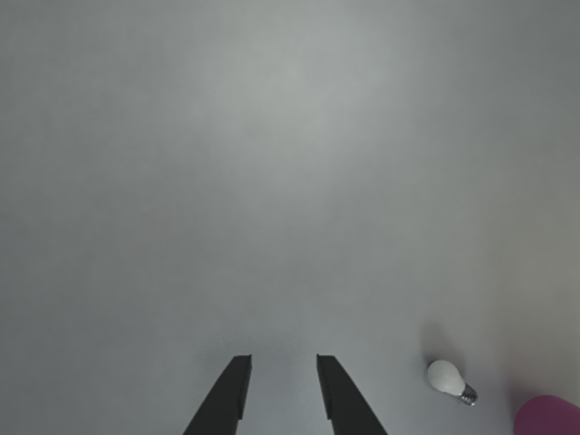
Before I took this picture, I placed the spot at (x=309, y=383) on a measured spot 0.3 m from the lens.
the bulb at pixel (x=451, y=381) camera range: 0.281 m
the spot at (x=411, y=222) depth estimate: 0.298 m
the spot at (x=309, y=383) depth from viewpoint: 0.3 m
